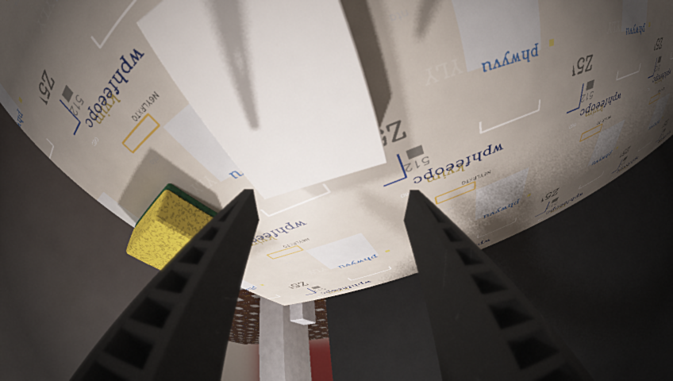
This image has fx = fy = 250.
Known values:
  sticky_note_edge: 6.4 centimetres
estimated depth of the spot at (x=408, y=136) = 15.5 centimetres
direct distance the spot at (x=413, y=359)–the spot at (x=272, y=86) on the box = 52.4 centimetres
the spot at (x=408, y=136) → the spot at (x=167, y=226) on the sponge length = 17.7 centimetres
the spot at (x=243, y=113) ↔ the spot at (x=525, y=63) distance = 17.1 centimetres
